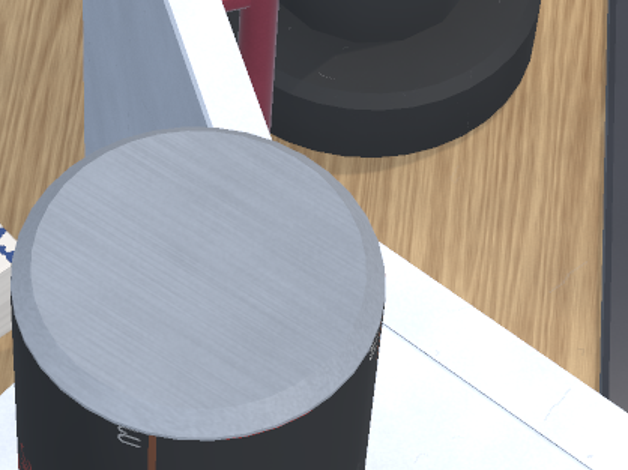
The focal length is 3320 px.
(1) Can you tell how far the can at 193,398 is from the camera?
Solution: 0.635 meters
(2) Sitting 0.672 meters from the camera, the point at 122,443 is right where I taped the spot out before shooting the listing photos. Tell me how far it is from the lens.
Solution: 0.672 meters
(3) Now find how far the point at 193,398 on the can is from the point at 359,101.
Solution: 0.506 meters
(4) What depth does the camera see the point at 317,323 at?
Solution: 0.677 meters
